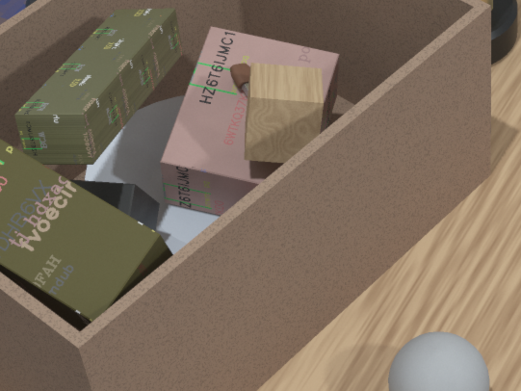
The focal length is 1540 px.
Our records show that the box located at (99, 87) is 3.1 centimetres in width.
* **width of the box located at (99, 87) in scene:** 3.1 centimetres.
